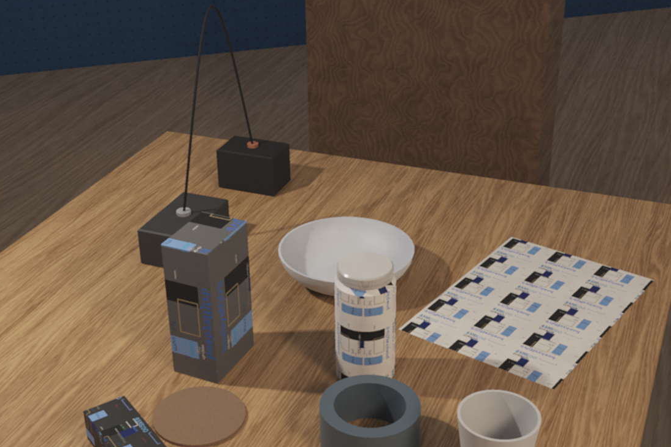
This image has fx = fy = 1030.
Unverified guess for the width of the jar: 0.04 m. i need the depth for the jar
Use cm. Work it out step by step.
True span ≈ 6.7 cm
Edges: (335, 316), (395, 315)
Apparent span = sqrt((395 - 335)^2 + (316 - 315)^2) = 60 px
Distance from the camera = focal length * true span / apparent span = 1030 * 6.7 / 60 = 115.0 cm
